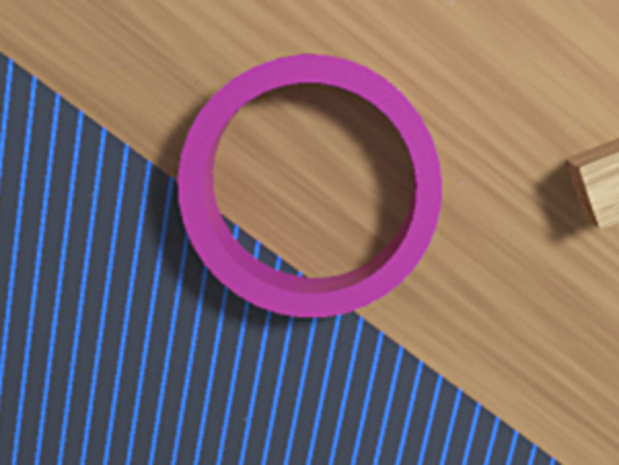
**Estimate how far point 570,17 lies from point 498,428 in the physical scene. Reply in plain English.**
Around 0.16m.

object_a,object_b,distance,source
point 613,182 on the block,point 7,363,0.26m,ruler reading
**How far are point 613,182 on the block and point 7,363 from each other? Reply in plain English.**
It comes to 0.26m.

